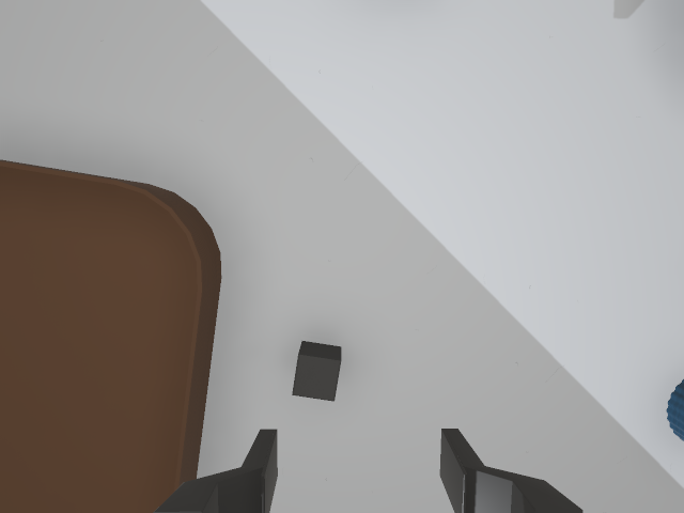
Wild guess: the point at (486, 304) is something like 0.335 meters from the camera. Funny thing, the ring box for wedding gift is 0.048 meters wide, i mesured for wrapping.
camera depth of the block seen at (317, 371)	0.233 meters.
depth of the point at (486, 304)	0.255 meters.
